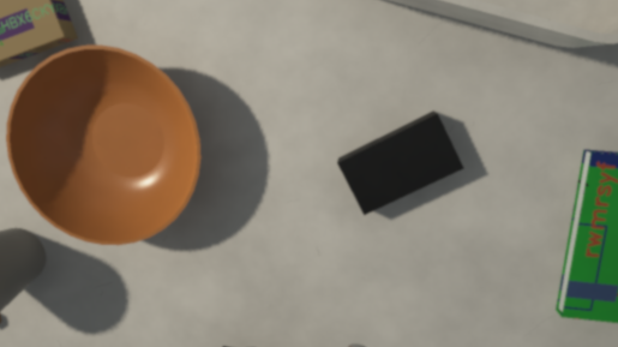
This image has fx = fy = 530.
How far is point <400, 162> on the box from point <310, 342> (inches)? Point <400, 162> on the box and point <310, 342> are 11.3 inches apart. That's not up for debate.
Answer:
11.3 inches
